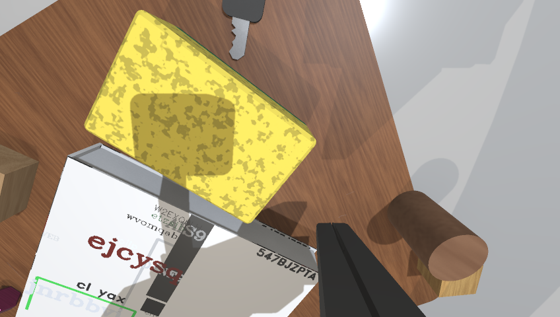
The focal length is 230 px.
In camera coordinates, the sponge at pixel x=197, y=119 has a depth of 10 centimetres.
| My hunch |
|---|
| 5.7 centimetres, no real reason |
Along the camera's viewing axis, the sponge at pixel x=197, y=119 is 10 centimetres out.
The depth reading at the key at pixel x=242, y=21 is 11.7 centimetres.
